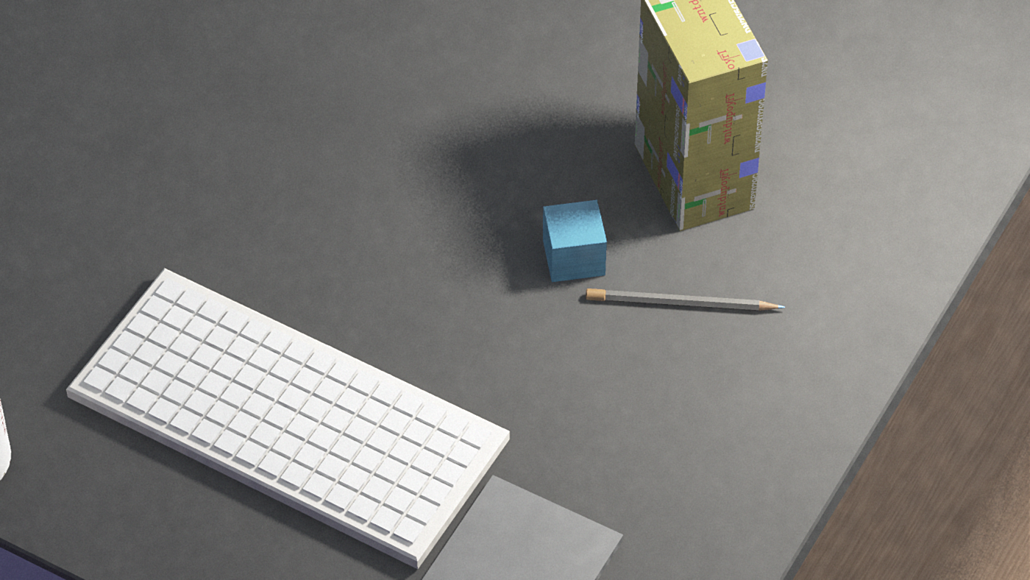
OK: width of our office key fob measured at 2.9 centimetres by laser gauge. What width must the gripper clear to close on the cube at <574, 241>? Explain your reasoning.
Depth ≈ 255.4 cm
Edge pixels: (543, 244), (605, 237)
Size in pixels = sqrt((605 - 543)^2 + (244 - 237)^2) = 62 px
Focal length ≈ 3400 px
Real size = depth * size in pixels / focal length = 255.4 * 62 / 3400 = 4.7 cm
